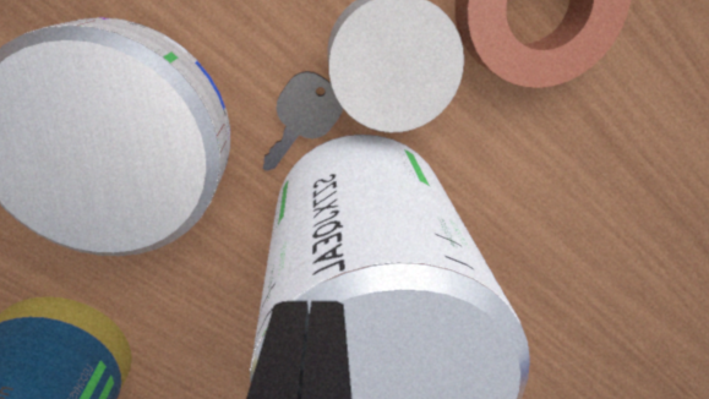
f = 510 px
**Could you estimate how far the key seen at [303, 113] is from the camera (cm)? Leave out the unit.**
20.6

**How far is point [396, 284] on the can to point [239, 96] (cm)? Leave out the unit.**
12.1

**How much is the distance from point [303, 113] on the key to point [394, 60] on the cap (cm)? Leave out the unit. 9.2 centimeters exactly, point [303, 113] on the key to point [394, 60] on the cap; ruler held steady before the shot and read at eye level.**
9.2

